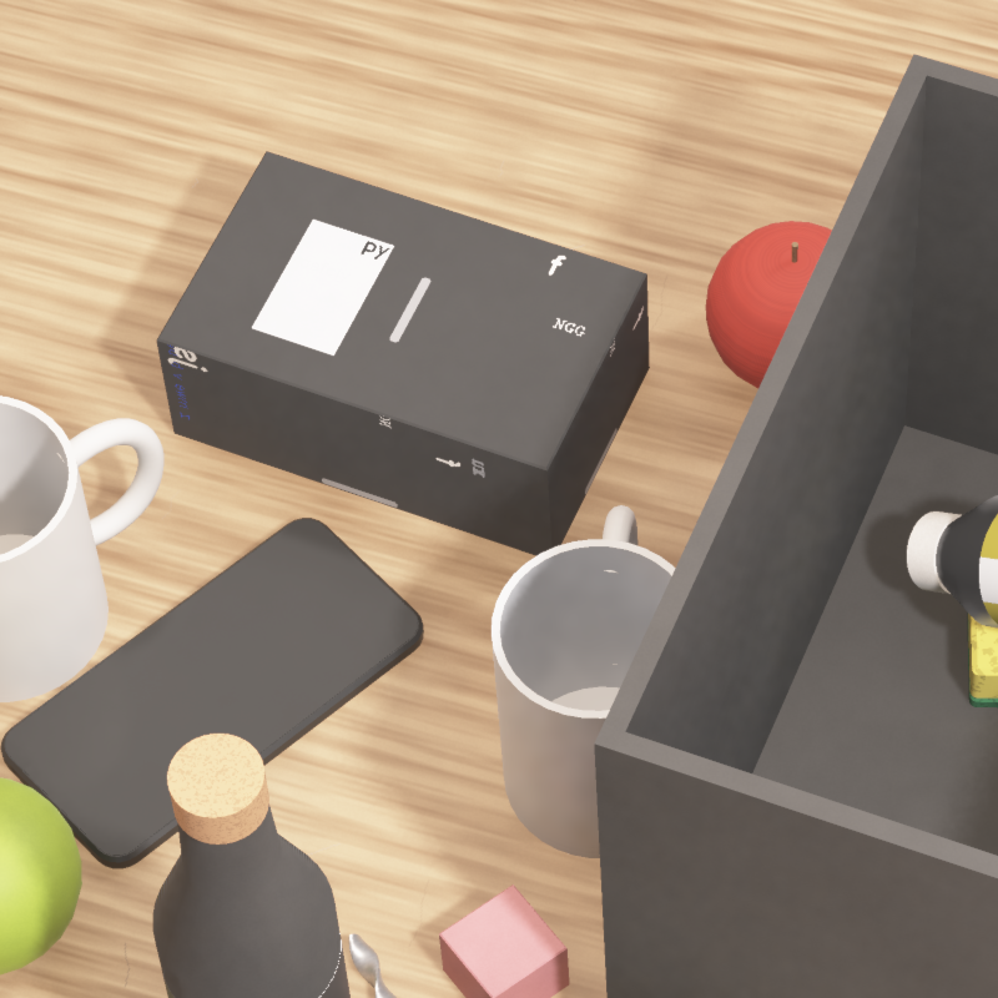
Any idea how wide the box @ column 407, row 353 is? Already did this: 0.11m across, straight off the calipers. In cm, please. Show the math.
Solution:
True size = 11.0 cm (as stated)
Answer: 11.0 cm
